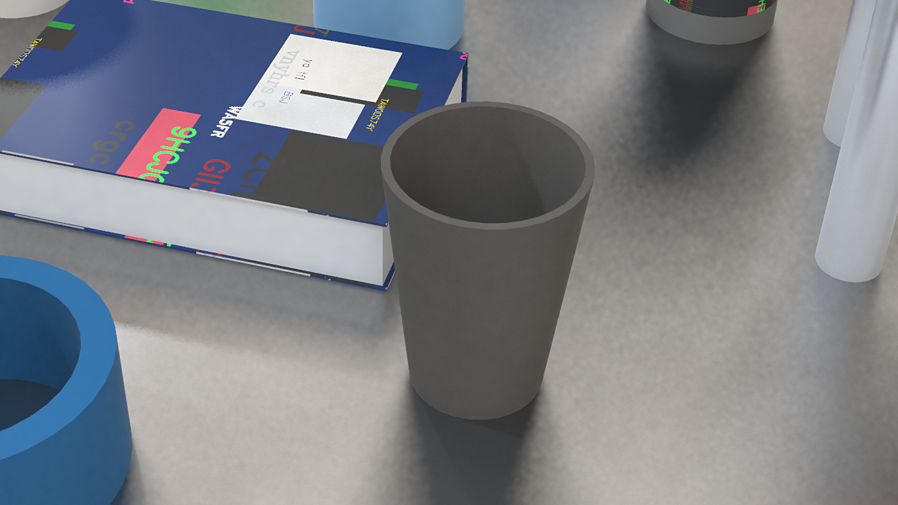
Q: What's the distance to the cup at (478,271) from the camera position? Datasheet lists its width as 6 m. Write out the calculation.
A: 6 m can't be right, so I'll go by the picture.
Actual size: about 6.0 cm
Edge pixels: (391, 236), (567, 281)
Size in the image = sqrt((567 - 391)^2 + (281 - 236)^2) = 182 px
Focal length: about 1520 px
Distance from the camera = focal length * actual size / size in the image = 1520 * 6.0 / 182 = 50.1 cm
